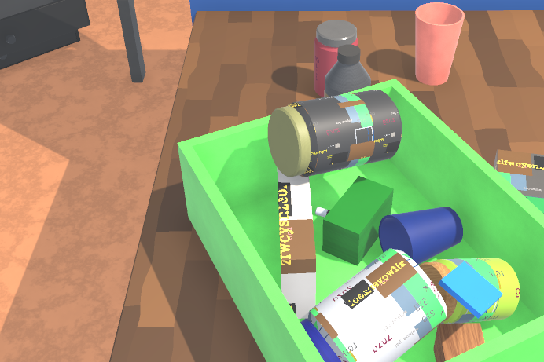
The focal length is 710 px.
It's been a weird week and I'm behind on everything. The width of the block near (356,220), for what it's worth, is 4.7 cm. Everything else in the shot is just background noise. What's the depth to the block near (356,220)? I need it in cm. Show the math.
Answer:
Real size = 4.7 cm (given)
Edges: (334, 206), (378, 231)
Size in the image = sqrt((378 - 334)^2 + (231 - 206)^2) = 51 px
Distance = focal length * real size / size in the image = 710 * 4.7 / 51 = 65.4 cm
